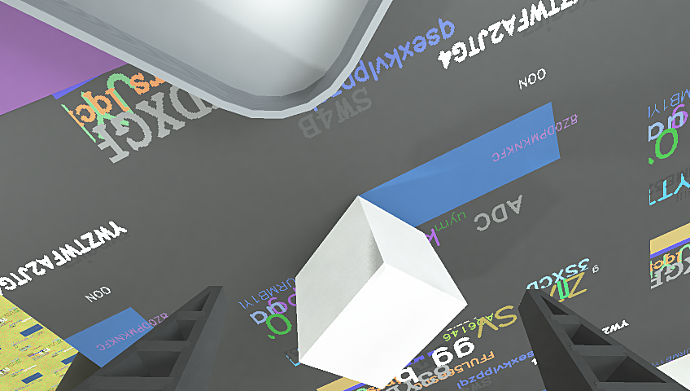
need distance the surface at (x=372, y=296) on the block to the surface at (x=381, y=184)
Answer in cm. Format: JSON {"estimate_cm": 6.5}
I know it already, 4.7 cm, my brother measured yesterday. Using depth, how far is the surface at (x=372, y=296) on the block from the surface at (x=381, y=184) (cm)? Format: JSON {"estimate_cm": 4.7}
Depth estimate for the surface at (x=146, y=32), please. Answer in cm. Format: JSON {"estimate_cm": 10}
